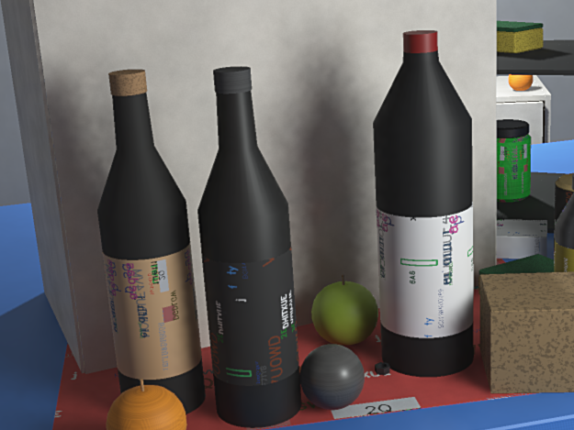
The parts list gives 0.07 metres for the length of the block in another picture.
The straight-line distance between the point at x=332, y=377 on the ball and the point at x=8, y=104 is 3.43 metres.
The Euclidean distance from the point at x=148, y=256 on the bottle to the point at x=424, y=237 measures 0.24 metres.
